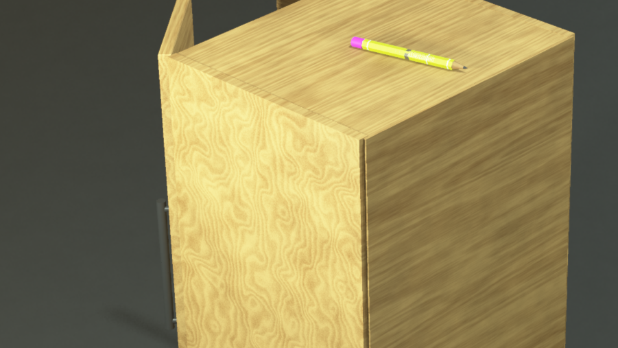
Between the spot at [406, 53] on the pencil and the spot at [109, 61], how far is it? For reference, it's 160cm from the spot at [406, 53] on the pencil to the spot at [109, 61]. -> 160cm.
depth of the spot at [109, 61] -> Approximately 373cm.
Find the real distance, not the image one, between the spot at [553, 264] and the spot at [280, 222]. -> Approximately 34cm.
